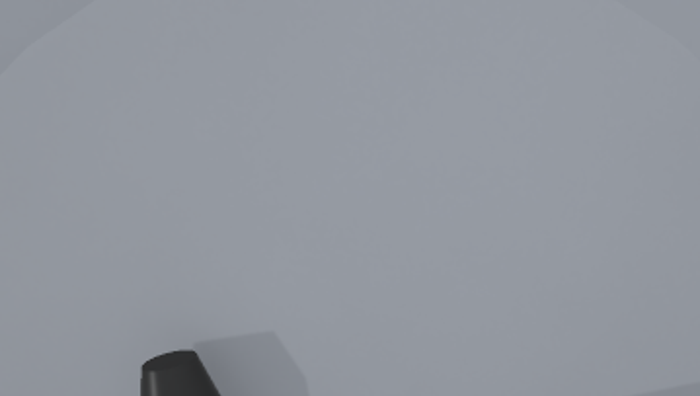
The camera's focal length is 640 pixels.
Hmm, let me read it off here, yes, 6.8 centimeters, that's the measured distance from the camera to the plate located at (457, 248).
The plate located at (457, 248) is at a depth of 6.8 centimeters.
